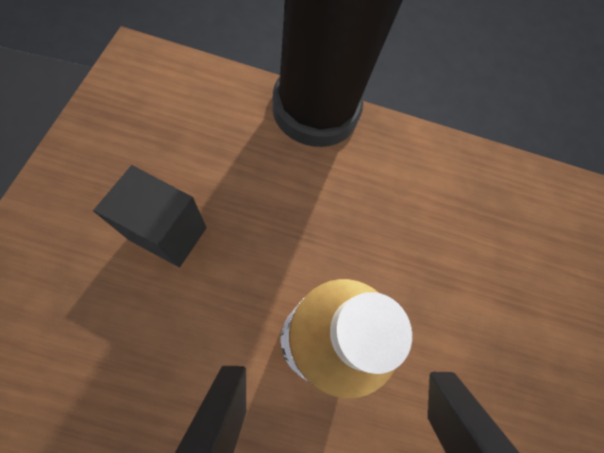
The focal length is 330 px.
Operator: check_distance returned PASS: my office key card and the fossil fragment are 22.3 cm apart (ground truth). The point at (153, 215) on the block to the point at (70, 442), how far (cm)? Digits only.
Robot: 16.1
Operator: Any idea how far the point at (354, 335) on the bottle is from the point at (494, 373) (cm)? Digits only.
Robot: 21.2
